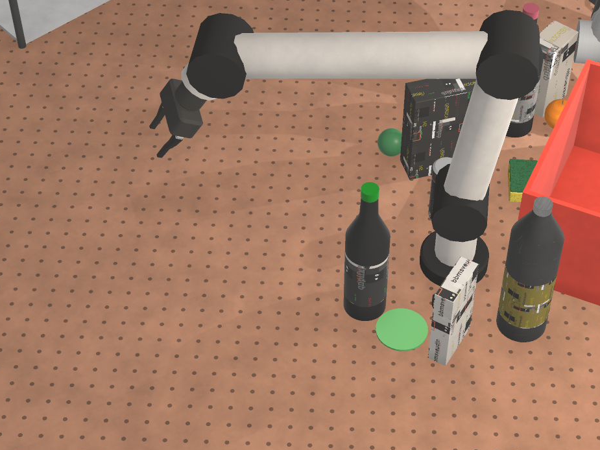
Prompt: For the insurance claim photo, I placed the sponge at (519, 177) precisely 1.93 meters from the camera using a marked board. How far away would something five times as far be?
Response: 9.65 meters

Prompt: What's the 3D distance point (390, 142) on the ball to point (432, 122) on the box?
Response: 0.1 meters

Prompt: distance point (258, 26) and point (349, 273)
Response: 0.62 meters

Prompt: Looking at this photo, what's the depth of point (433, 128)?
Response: 1.89 meters

